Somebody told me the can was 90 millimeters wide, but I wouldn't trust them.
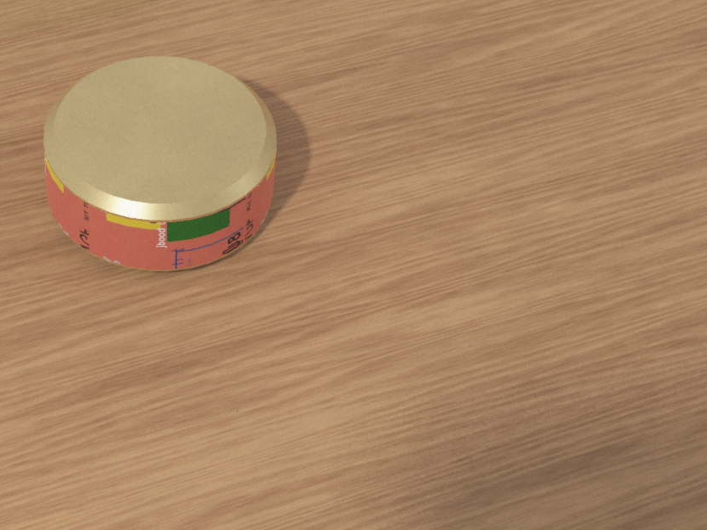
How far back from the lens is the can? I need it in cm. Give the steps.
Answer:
True size ~ 8.2 cm
Edge pixels: (44, 163), (275, 163)
Size in pixels = 275 - 44 = 231 px
Focal length ~ 1650 px
Distance from the camera = focal length * true size / size in pixels = 1650 * 8.2 / 231 = 58.6 cm
